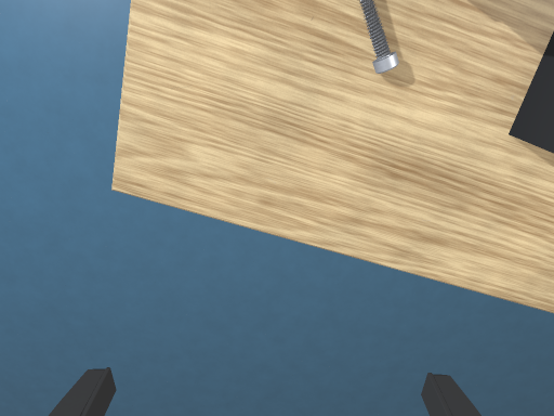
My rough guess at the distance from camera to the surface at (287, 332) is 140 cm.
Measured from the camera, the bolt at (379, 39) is 17 cm away.
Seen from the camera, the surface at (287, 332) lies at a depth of 118 cm.
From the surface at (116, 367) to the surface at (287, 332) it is 67 cm.
